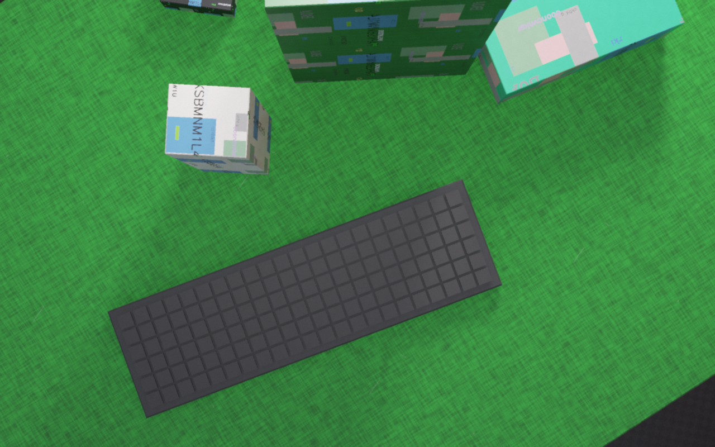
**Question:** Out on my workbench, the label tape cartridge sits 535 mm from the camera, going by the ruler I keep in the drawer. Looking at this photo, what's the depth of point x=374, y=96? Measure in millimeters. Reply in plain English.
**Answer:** Maybe 966 mm.

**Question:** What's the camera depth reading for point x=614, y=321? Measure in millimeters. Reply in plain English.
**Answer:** Roughly 959 mm from the viewpoint.

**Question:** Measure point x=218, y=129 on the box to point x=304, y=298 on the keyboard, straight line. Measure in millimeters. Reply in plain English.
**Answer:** Close to 256 mm.

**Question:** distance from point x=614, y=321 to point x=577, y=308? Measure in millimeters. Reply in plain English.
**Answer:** Looks like 44 mm.

